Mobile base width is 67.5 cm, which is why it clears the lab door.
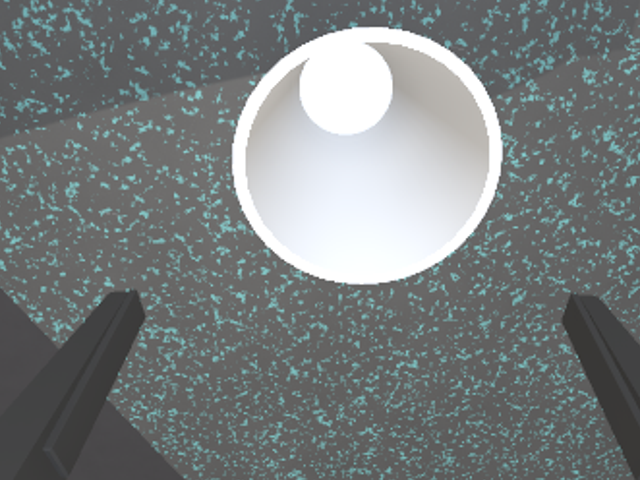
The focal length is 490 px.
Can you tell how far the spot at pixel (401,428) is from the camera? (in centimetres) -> 31.9 cm
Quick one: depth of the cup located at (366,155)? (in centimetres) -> 19.9 cm
